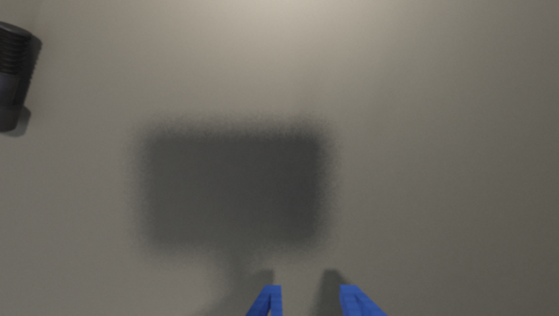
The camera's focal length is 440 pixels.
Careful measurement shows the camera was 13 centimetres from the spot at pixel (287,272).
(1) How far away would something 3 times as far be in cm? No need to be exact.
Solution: 39 centimetres
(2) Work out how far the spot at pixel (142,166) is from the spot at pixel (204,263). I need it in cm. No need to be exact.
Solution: 3 centimetres
